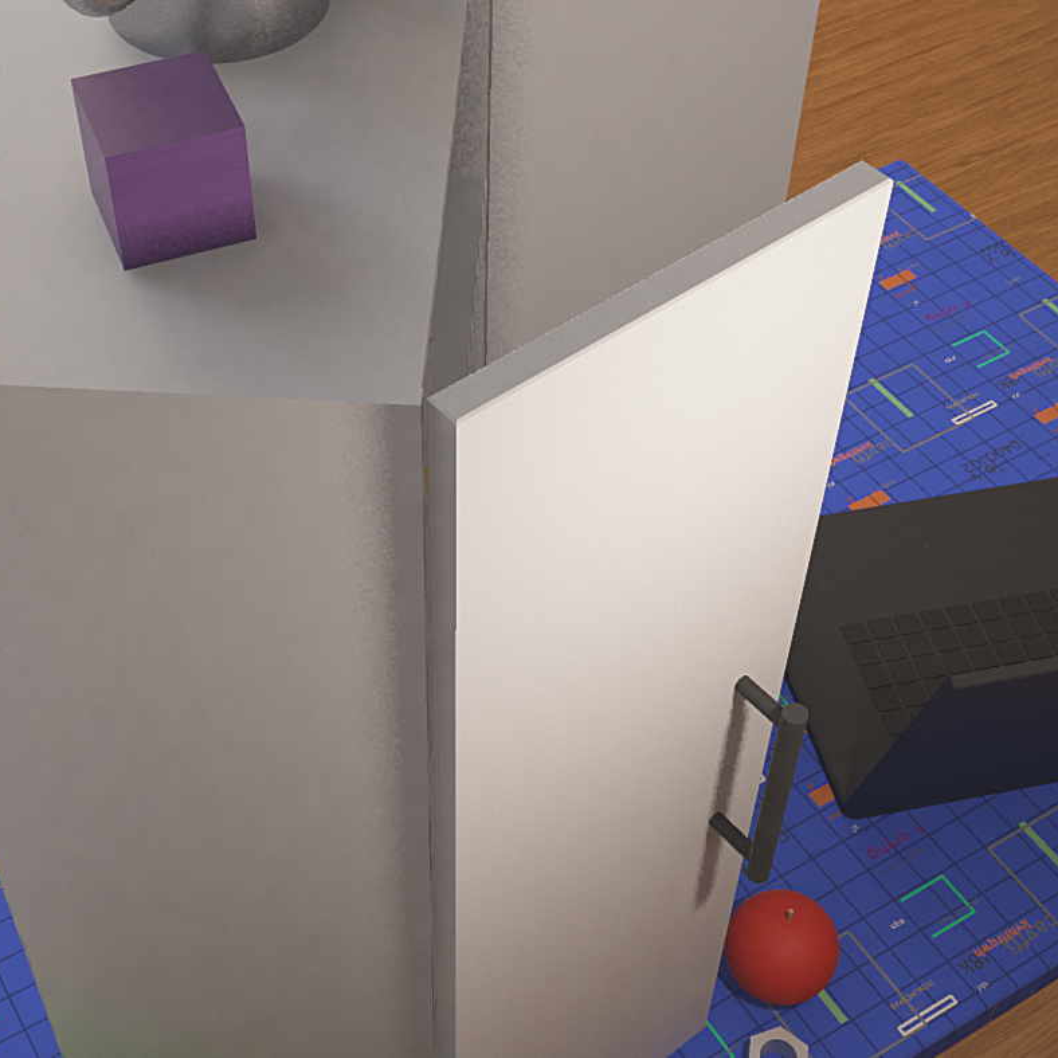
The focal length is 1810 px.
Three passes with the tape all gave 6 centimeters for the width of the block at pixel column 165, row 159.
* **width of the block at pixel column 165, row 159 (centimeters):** 6
